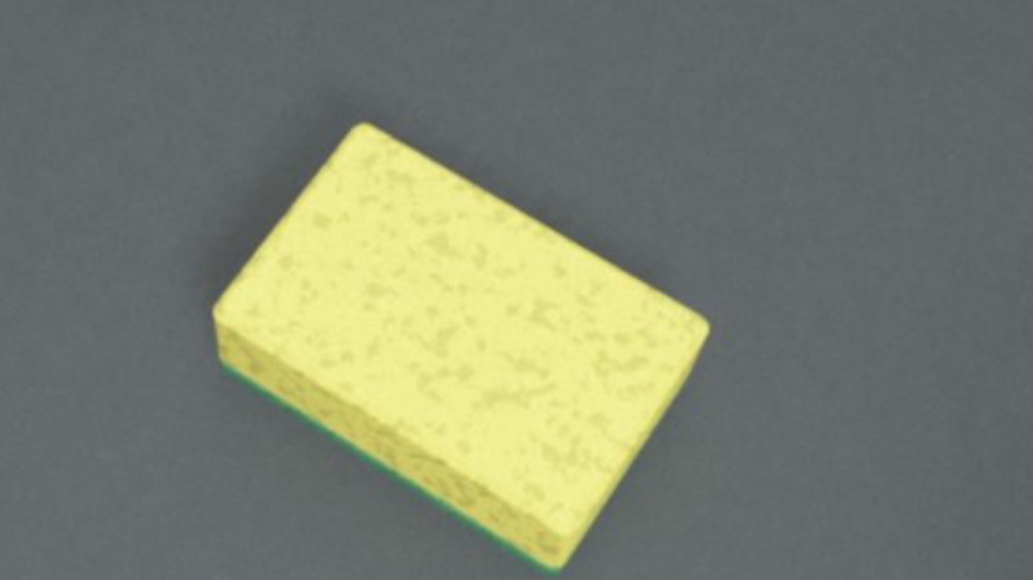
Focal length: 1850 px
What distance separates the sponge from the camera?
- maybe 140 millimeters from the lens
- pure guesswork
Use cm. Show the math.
Actual span ~ 10.2 cm
Edges: (276, 227), (637, 455)
Span in the image = sqrt((637 - 276)**2 + (455 - 227)**2) = 427 px
Distance from the camera = focal length * actual span / span in the image = 1850 * 10.2 / 427 = 44.2 cm
